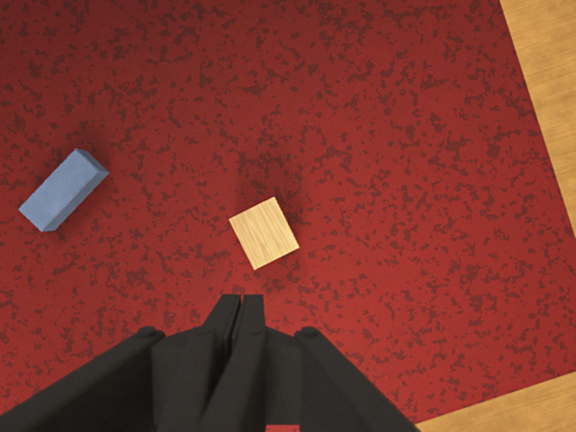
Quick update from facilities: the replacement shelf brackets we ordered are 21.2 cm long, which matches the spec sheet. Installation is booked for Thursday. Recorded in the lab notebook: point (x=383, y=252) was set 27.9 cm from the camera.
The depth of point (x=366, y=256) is 27.9 cm.
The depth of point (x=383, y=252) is 27.9 cm.
